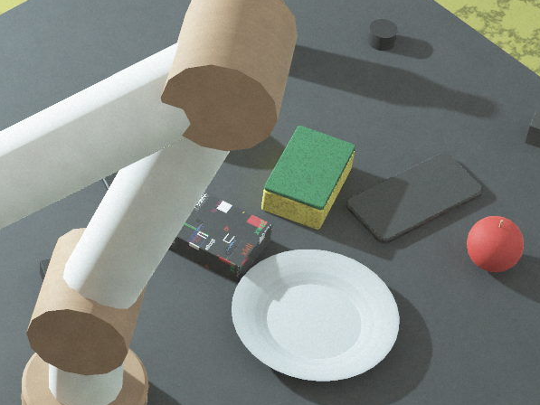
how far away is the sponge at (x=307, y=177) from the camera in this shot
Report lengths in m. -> 2.2 m from the camera.
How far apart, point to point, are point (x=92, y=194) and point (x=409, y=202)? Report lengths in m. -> approx 0.36 m
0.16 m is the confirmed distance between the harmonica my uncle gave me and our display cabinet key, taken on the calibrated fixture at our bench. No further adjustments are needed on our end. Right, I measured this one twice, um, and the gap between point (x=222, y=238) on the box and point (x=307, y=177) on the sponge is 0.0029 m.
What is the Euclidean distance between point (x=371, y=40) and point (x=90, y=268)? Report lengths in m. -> Roughly 0.71 m in a straight line.
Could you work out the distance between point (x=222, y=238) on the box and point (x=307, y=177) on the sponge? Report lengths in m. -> 0.0029 m can't be right. It looks like about 0.13 m.
